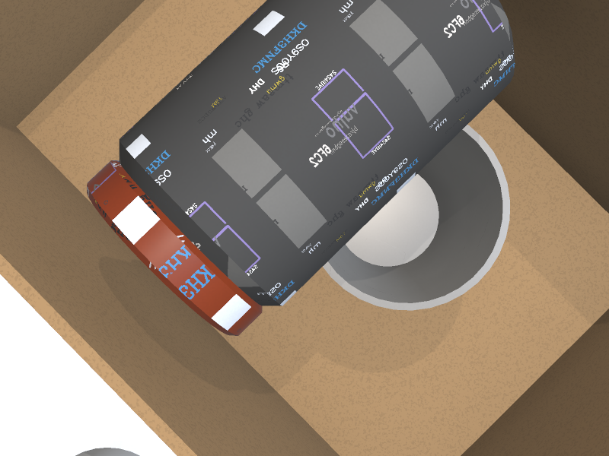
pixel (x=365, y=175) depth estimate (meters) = 0.228
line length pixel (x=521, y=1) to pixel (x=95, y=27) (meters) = 0.212
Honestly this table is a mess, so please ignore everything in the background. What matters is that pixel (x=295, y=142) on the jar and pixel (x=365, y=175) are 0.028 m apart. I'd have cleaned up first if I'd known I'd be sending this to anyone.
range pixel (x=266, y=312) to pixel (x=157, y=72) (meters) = 0.152
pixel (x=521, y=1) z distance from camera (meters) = 0.296
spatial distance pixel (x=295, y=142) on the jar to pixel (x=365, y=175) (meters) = 0.028
